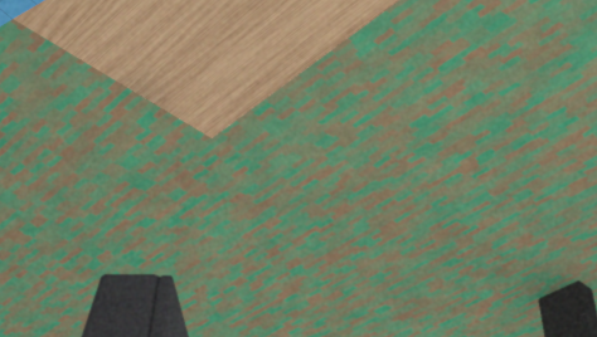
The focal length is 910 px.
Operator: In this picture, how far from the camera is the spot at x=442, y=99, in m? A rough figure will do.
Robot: 1.5
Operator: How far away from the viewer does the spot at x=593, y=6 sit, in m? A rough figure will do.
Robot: 1.3
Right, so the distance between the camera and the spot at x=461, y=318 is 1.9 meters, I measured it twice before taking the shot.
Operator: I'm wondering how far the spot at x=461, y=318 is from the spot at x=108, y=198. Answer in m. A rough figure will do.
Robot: 0.8
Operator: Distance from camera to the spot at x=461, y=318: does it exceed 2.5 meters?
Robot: no
